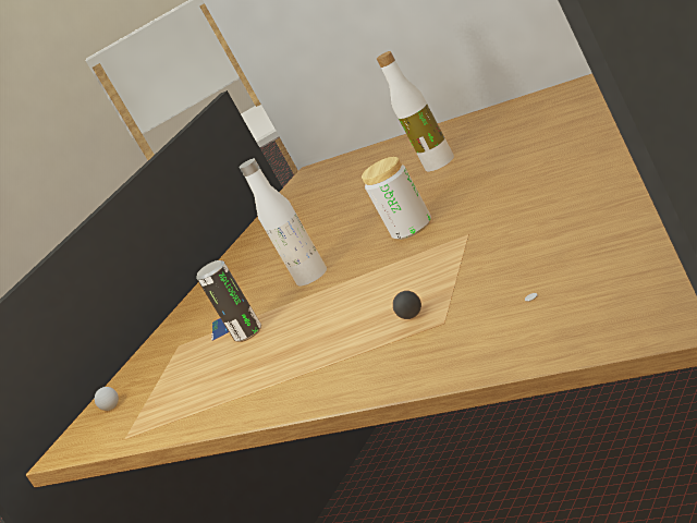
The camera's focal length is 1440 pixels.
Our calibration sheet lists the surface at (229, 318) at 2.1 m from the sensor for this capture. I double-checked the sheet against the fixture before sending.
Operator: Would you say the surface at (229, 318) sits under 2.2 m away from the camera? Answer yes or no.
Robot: Yes
